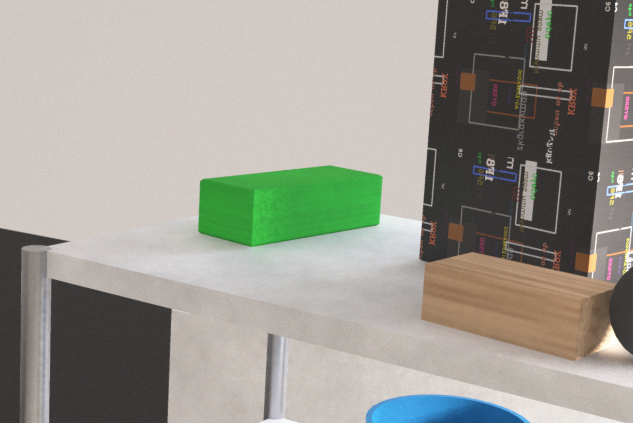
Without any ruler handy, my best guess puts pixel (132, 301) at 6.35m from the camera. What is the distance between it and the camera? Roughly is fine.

5.36m

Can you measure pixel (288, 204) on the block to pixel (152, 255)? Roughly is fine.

0.09m

